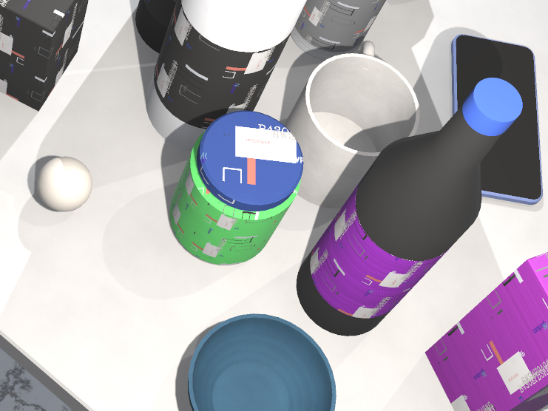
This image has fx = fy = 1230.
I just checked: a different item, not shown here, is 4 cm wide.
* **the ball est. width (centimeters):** 4.2
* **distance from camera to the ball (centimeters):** 93
